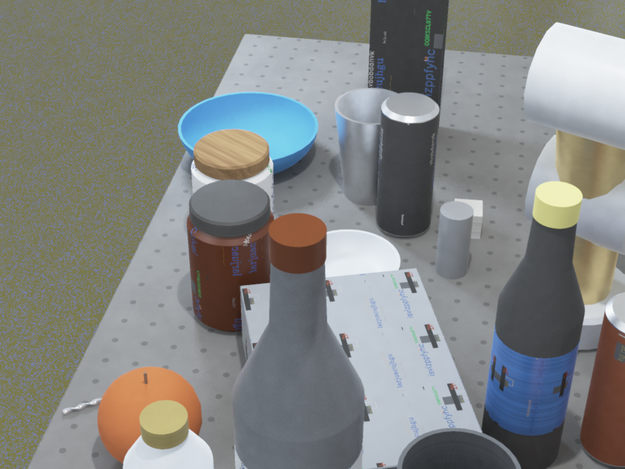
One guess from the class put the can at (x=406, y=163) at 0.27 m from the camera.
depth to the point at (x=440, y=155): 1.206 m
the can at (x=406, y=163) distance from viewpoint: 1.03 m
